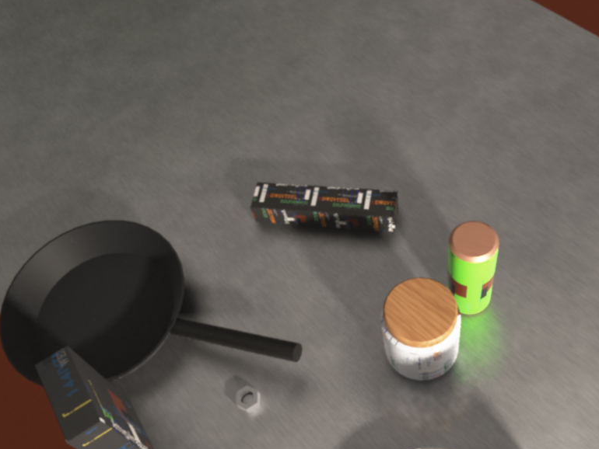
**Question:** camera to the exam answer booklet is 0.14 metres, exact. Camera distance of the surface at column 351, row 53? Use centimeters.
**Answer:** 110.6 cm.

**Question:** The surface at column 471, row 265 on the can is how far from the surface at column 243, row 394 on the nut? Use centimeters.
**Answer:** 30.8 cm.

